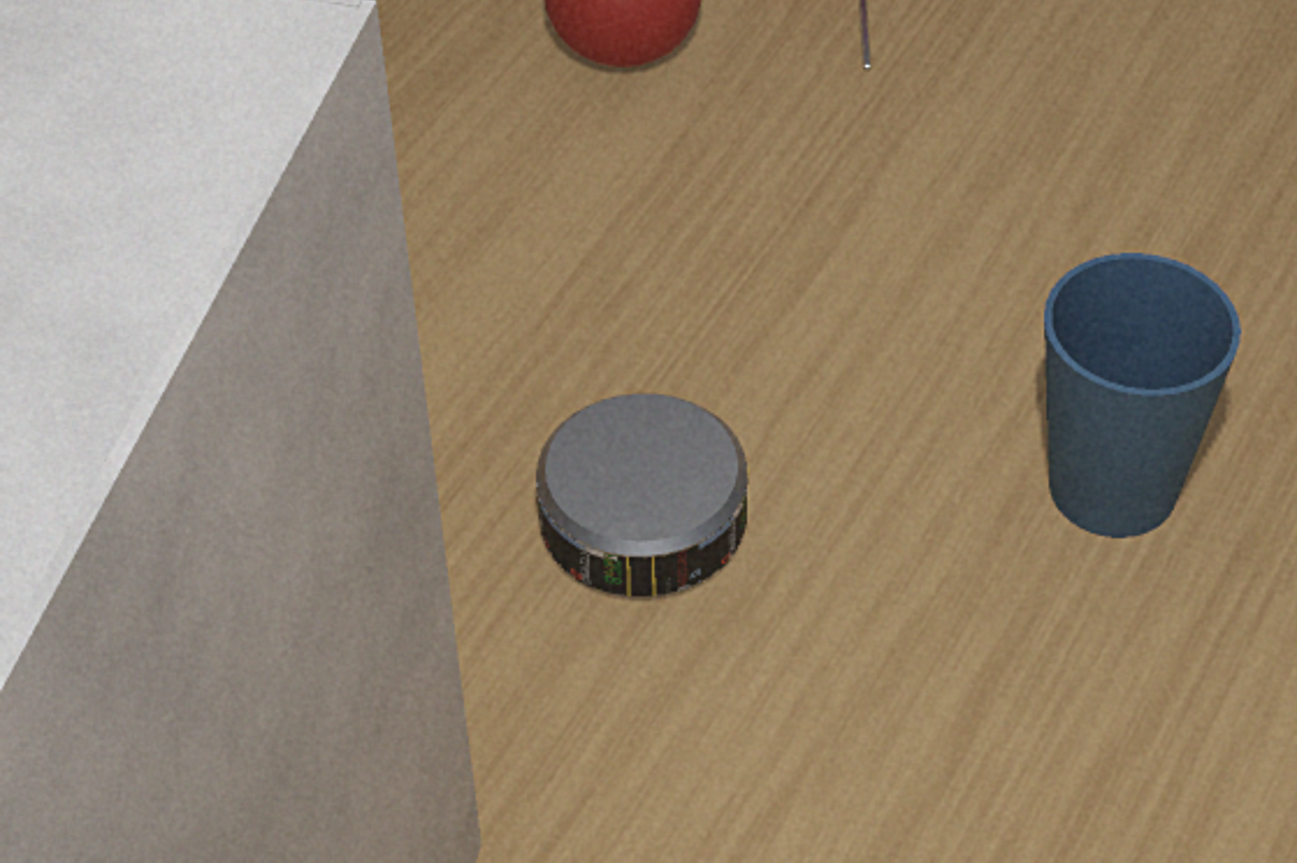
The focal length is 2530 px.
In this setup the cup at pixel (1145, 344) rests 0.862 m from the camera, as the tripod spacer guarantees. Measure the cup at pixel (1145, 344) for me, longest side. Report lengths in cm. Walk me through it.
Depth: about 86.2 cm (as stated)
Opposite edges: (1142, 254), (1142, 532)
Apparent span = 532 - 254 = 278 px
Actual span = depth * apparent span / focal length = 86.2 * 278 / 2530 = 9.5 cm
